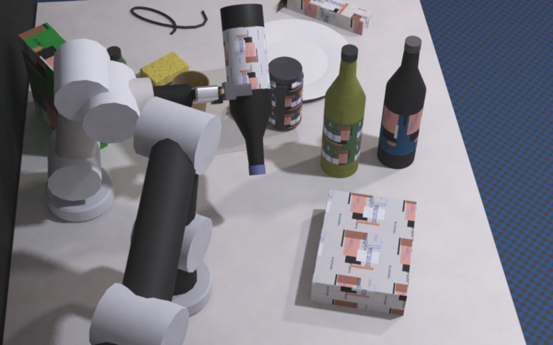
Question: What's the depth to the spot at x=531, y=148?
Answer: 3.03 meters

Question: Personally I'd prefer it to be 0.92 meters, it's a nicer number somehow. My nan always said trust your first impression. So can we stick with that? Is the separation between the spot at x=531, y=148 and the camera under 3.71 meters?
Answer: yes

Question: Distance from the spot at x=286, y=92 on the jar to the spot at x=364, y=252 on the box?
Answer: 0.38 meters

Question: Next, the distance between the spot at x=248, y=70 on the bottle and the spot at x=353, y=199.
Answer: 0.32 meters

